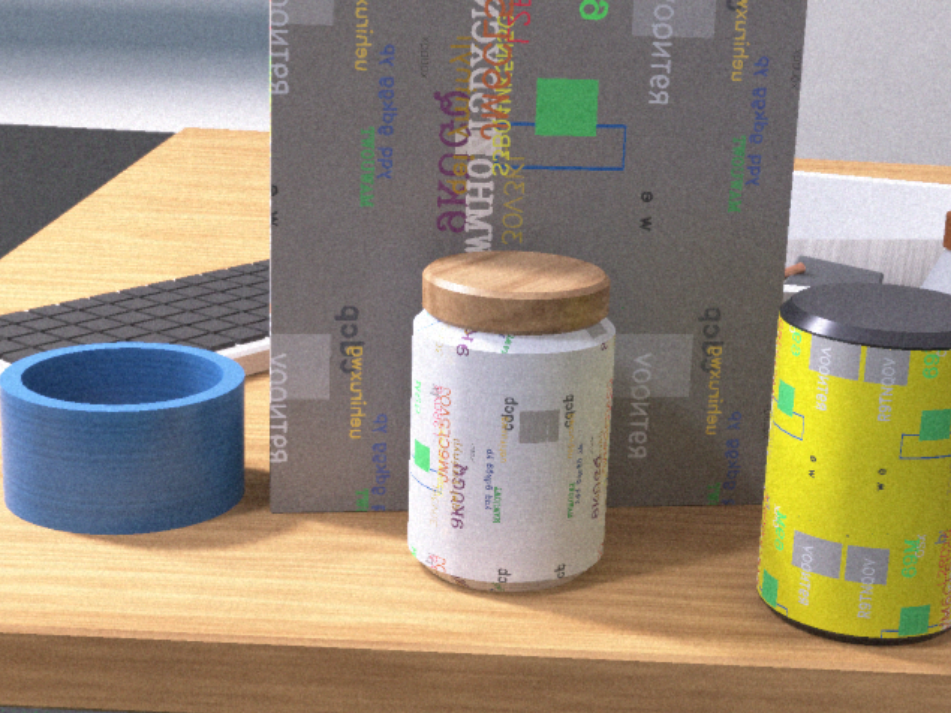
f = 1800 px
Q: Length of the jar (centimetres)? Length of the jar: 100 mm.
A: 10 centimeters
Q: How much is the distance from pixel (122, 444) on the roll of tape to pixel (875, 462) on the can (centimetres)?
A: roughly 22.5 centimeters
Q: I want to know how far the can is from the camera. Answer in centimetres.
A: roughly 48.1 centimeters
